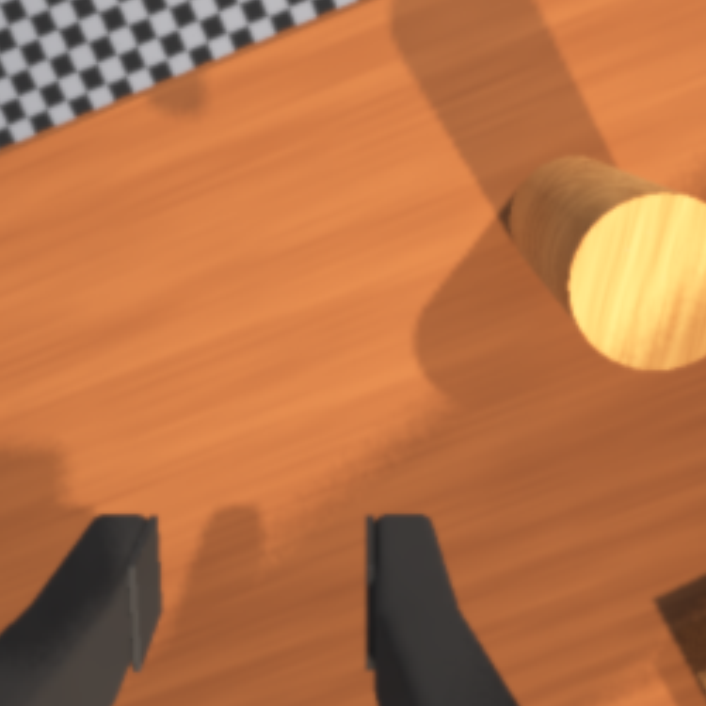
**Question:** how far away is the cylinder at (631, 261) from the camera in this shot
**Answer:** 17.7 centimetres

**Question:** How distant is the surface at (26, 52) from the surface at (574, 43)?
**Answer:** 99 centimetres

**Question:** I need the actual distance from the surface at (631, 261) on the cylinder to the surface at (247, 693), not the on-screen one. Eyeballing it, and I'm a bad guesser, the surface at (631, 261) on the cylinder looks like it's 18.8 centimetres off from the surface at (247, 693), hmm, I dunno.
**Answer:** 19.7 centimetres

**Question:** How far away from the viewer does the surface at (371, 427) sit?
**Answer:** 27.8 centimetres

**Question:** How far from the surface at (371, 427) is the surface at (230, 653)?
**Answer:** 8.6 centimetres

